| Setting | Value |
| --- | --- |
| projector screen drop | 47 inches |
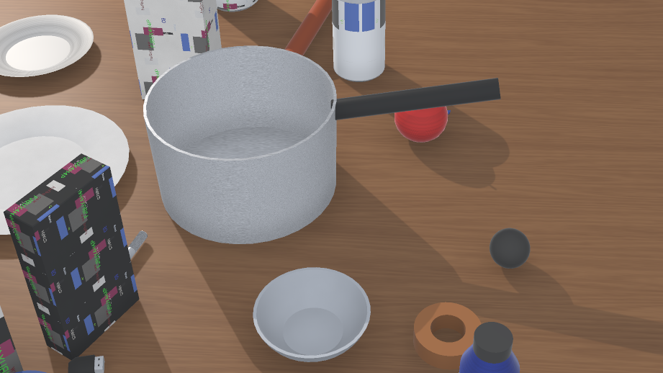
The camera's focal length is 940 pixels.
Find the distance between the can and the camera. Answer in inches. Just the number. 44.9
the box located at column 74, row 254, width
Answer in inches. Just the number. 3.8
